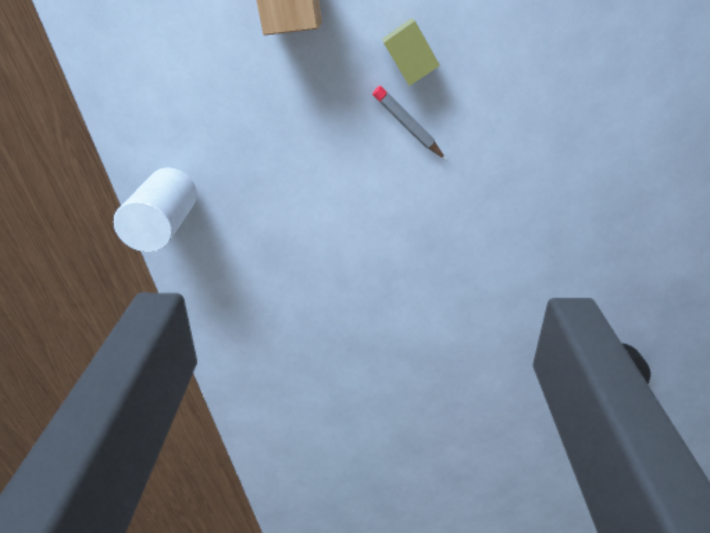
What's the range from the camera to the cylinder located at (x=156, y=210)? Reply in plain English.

It's roughly 15.5 inches from the lens.

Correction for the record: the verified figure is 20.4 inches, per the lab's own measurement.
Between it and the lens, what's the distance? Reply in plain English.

That's 20.4 inches.

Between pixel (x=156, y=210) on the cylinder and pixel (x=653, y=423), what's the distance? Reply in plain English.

Straight line: 19.5 inches.

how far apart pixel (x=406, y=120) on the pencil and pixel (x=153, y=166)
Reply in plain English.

It comes to 11.6 inches.

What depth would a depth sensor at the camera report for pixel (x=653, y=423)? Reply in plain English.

4.2 inches.

